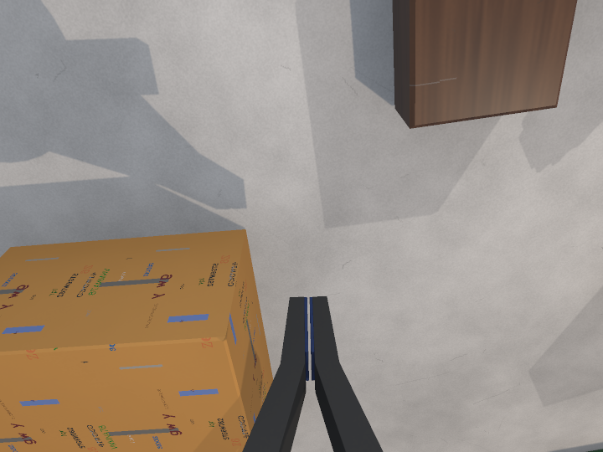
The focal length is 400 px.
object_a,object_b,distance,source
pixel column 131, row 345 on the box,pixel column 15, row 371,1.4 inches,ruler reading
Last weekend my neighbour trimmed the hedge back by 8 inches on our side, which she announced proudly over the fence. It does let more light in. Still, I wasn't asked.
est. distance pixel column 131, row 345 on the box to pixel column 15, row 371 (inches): 1.4
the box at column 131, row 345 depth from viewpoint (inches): 4.3
